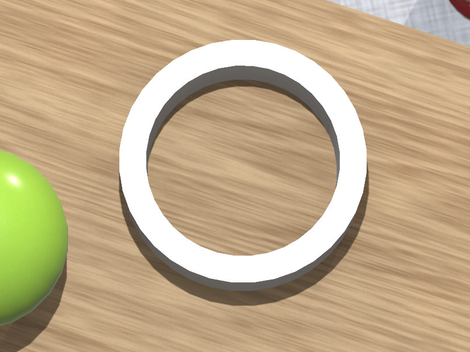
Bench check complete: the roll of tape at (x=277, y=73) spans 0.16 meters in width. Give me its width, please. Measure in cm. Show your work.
True span = 16.0 cm, as given
Answer: 16.0 cm
